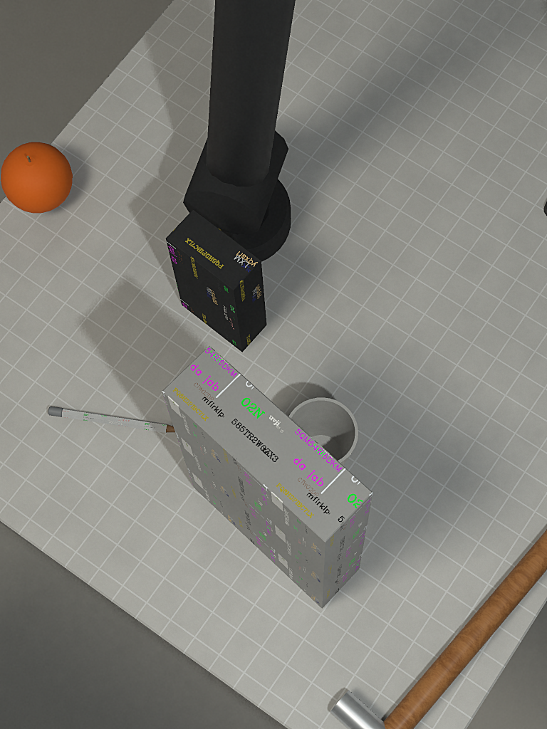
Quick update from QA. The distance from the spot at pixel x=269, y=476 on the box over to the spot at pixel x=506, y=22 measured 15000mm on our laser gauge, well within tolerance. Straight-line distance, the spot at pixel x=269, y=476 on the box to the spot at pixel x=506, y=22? About 736mm, going by the photo. Is 15000mm a typo?
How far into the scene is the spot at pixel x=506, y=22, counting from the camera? ~1473mm.
